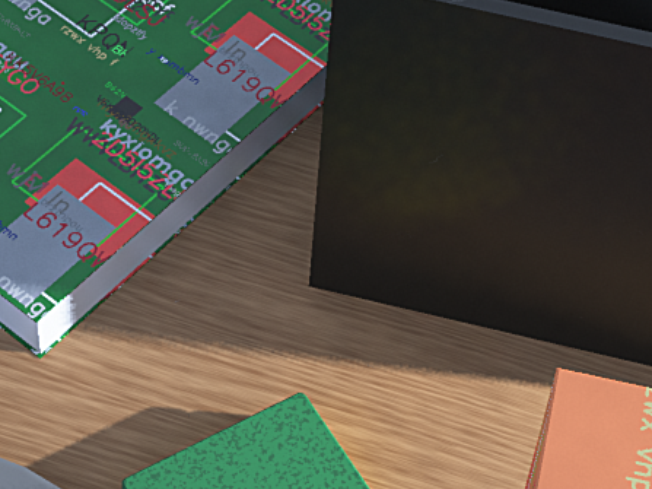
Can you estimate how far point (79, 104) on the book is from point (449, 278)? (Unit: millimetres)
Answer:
205 millimeters
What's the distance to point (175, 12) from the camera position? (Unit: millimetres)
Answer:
1067 millimeters
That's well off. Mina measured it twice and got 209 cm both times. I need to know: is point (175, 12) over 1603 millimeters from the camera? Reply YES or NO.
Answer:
YES
